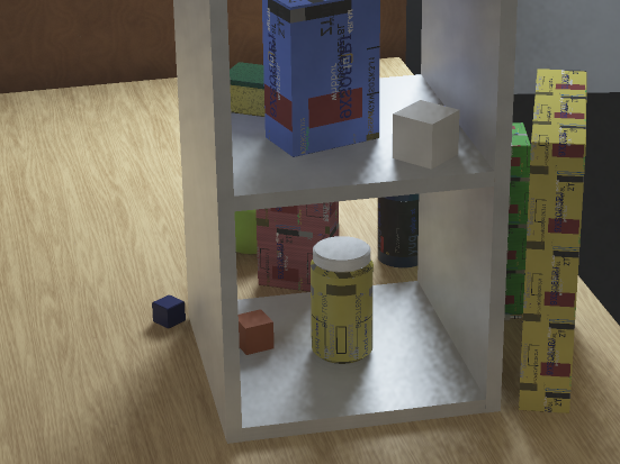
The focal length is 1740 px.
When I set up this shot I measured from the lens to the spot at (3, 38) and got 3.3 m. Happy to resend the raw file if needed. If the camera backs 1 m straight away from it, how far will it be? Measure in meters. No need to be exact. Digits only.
4.3
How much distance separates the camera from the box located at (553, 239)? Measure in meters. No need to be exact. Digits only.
2.2
